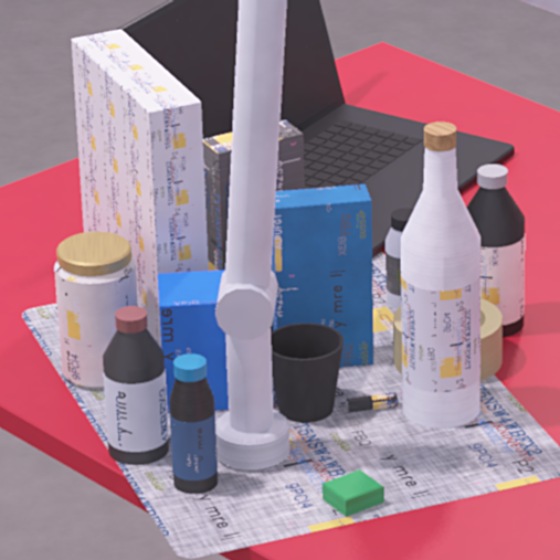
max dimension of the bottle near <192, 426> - 14 centimeters
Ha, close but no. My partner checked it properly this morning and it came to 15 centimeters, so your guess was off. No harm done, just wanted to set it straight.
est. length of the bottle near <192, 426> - 15 centimeters
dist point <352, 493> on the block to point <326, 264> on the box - 33 centimeters
